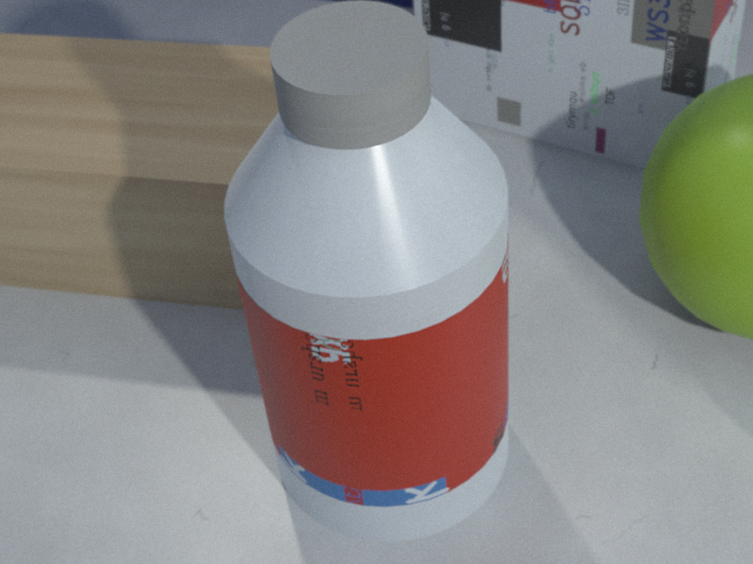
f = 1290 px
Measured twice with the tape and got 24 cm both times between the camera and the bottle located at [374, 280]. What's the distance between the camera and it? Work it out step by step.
Distance = 24.0 cm, as given
No estimate is needed, so the answer is 24.0 cm.
